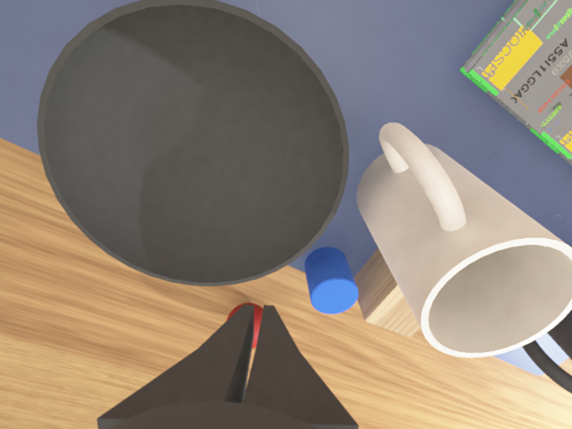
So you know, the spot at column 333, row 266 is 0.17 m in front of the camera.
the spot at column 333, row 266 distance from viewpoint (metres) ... 0.17
